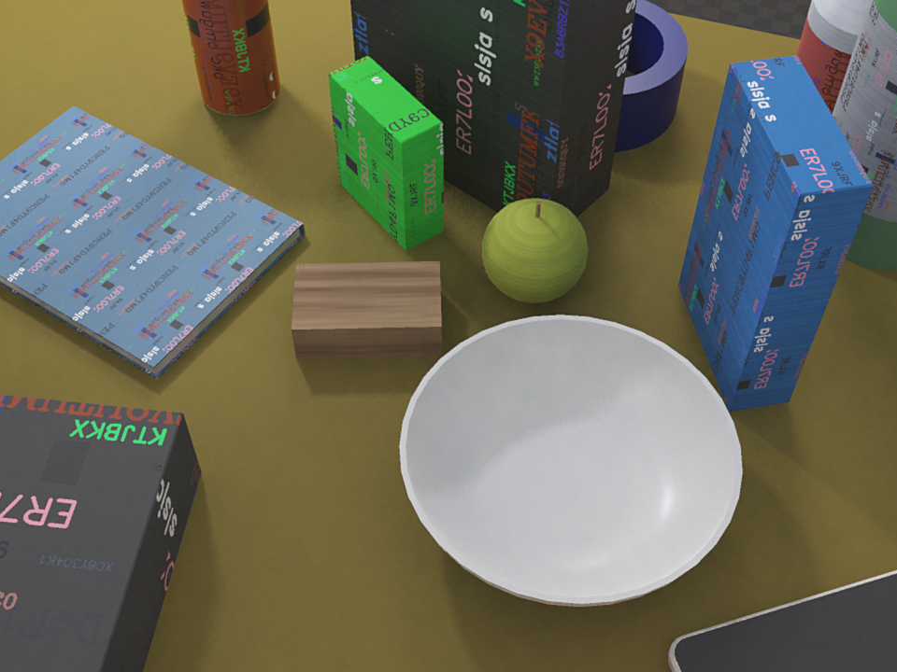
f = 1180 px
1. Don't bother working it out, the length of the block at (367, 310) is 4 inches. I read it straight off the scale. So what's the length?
4 inches.
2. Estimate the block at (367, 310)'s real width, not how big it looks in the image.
3 inches wide.
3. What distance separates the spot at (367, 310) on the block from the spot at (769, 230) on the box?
It comes to 11 inches.
